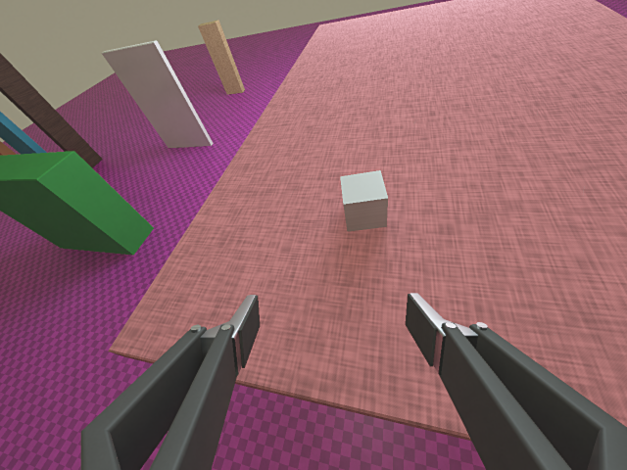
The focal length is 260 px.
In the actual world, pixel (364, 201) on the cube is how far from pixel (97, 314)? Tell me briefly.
The distance from pixel (364, 201) on the cube to pixel (97, 314) is 57.5in.
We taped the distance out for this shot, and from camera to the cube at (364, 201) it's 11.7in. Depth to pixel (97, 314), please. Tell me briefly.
In camera coordinates, pixel (97, 314) has a depth of 47.1in.
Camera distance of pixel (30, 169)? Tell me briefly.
Pixel (30, 169) is at a depth of 42.1in.
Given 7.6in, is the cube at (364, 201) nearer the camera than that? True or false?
false
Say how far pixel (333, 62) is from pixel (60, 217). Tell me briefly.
As the crow flies, pixel (333, 62) to pixel (60, 217) is 55.9in.
